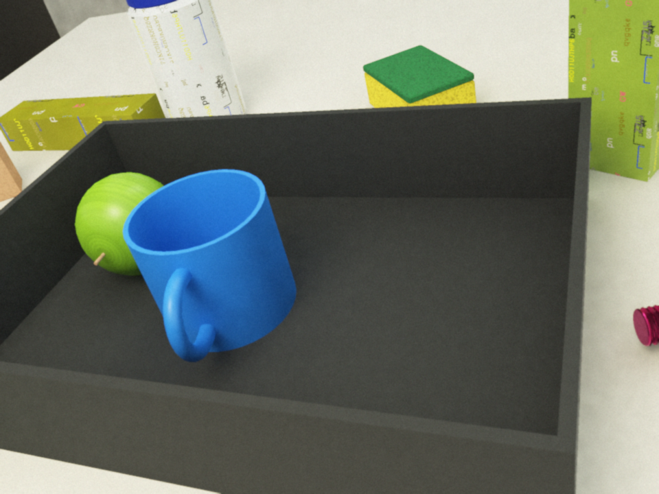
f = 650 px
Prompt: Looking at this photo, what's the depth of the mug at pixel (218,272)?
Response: 363 mm

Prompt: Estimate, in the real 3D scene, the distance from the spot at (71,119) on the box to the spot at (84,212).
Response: 275 mm

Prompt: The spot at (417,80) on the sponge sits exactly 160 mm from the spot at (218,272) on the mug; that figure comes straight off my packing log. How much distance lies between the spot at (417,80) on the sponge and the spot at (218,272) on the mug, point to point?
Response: 160 mm

